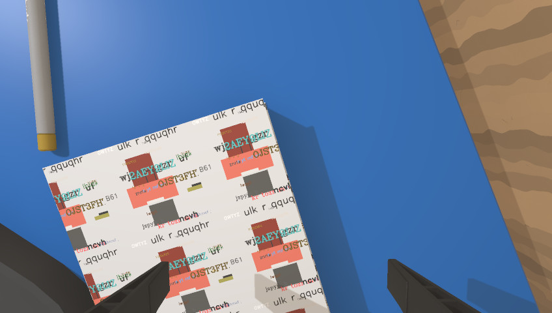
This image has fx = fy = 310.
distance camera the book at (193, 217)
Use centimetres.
18.1 centimetres
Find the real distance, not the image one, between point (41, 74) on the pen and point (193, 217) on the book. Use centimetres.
13.4 centimetres
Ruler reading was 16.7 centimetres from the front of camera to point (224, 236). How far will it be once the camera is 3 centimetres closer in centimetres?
13.7 centimetres
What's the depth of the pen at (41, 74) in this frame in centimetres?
18 centimetres
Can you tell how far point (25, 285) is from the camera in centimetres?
17.6 centimetres
